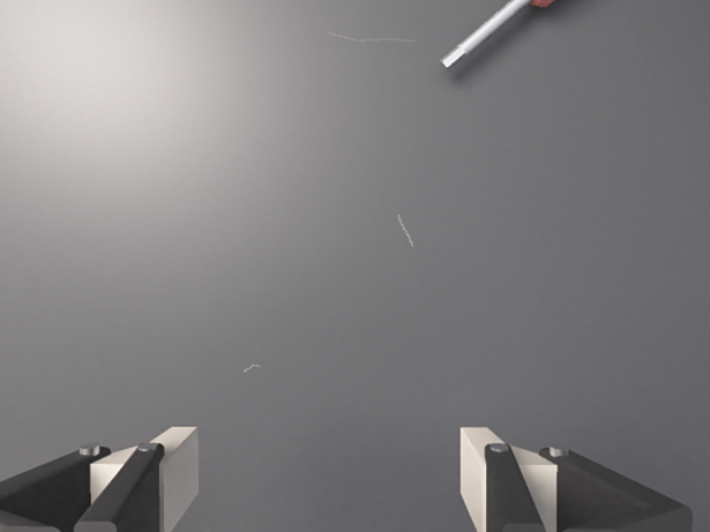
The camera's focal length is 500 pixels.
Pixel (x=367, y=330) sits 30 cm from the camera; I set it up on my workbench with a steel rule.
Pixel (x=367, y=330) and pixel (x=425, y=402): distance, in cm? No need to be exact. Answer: 6
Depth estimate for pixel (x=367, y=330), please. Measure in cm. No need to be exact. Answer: 30
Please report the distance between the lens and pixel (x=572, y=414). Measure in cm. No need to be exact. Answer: 30
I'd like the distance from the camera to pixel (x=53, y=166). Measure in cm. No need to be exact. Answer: 29
